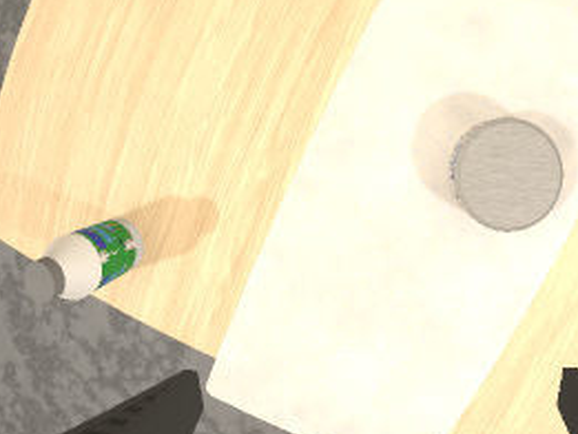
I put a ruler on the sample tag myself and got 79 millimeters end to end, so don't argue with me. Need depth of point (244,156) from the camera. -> 378 millimeters
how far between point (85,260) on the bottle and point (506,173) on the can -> 311 millimeters
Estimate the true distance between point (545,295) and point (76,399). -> 1517 millimeters
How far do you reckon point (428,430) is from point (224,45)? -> 383 millimeters
